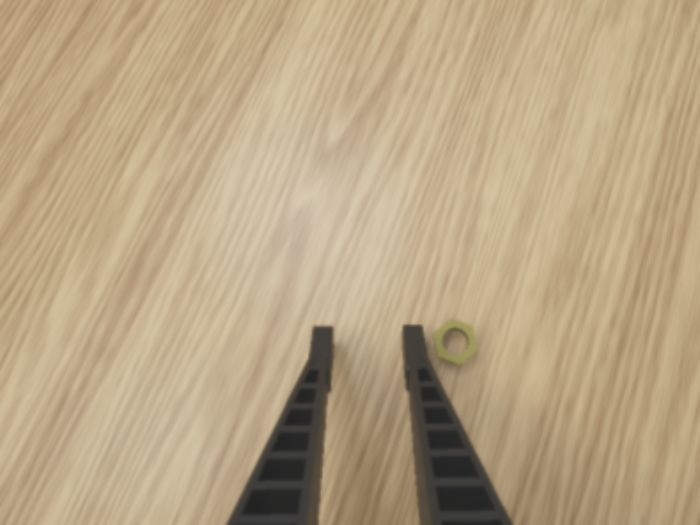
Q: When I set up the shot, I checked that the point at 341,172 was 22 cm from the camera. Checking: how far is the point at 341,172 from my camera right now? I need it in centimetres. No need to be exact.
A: 22 cm from the camera.
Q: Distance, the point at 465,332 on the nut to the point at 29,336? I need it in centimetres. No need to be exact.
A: It comes to 17 cm.
